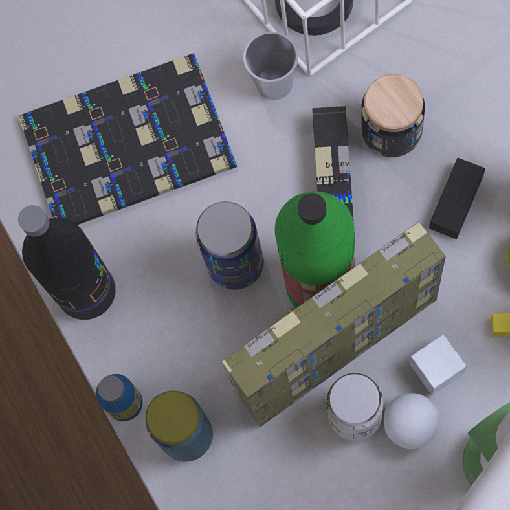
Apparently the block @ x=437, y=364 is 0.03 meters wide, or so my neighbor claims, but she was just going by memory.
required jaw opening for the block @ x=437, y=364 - 0.05 meters.
